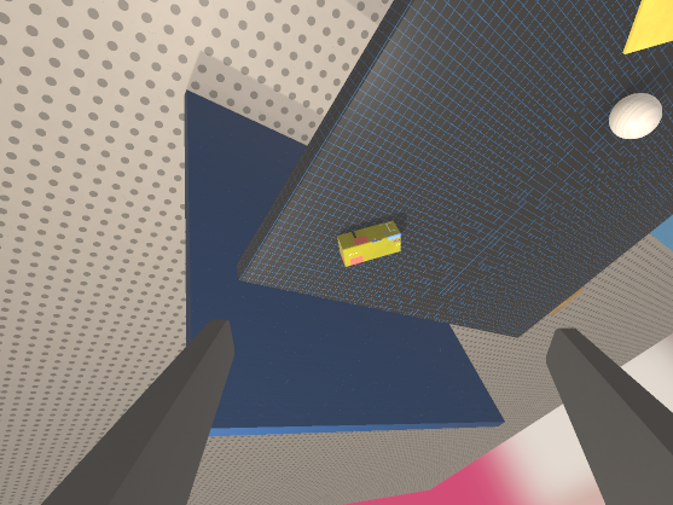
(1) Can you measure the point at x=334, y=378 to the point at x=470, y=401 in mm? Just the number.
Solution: 326
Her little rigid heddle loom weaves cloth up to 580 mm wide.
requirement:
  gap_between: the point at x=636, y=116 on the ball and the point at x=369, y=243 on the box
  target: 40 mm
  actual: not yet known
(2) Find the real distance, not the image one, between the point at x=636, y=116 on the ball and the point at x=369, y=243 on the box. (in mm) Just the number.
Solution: 309
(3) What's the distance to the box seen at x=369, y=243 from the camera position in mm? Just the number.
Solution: 439
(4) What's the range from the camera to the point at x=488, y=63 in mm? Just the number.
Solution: 356
